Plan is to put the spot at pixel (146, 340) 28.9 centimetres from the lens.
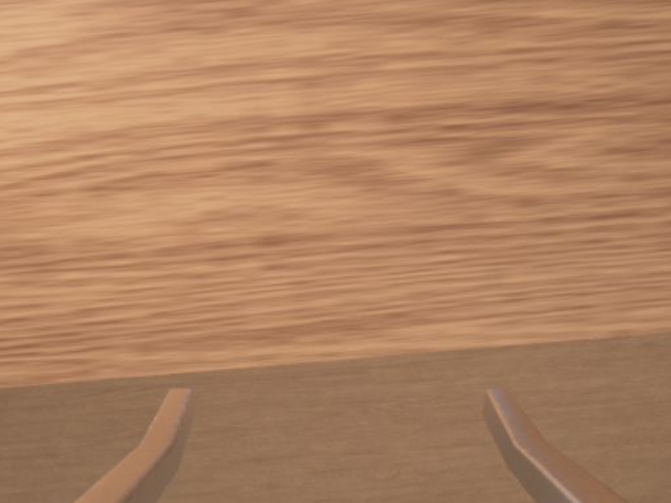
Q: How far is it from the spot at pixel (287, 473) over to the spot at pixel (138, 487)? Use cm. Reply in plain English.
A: Between the spot at pixel (287, 473) and the spot at pixel (138, 487), the distance is 204.9 centimetres.
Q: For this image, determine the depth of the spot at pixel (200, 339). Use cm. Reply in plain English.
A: The camera is separated from the spot at pixel (200, 339) by 51 centimetres.
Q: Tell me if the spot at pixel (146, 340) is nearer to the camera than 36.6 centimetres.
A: nope
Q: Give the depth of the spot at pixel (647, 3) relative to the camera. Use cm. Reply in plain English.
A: The depth at the spot at pixel (647, 3) is 40.2 centimetres.
